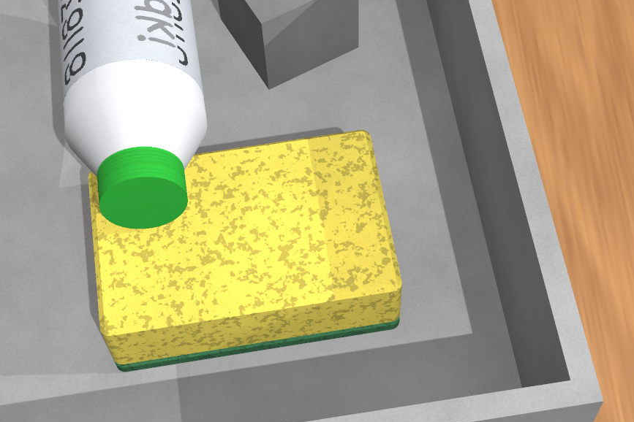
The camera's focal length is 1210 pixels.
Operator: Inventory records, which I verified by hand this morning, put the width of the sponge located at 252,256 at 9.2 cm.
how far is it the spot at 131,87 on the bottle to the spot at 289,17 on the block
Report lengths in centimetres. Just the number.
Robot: 7.5
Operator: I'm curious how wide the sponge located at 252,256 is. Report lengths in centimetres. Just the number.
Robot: 9.2
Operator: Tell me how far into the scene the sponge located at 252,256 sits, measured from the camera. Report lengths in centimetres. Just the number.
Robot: 37.4
